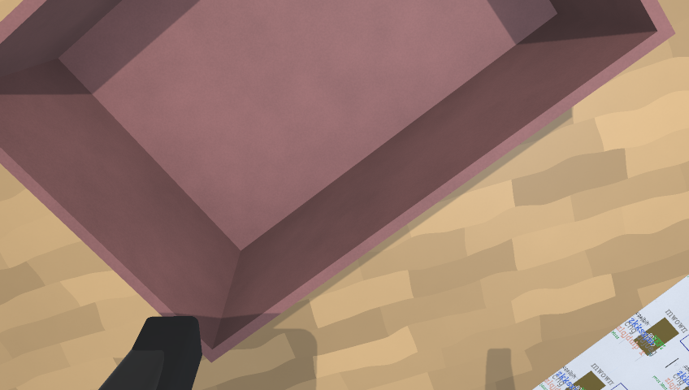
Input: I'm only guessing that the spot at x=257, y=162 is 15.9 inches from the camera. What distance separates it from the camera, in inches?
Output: Somewhere near 11.5 inches.
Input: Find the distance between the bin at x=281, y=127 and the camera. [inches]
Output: The camera is 11.3 inches from the bin at x=281, y=127.
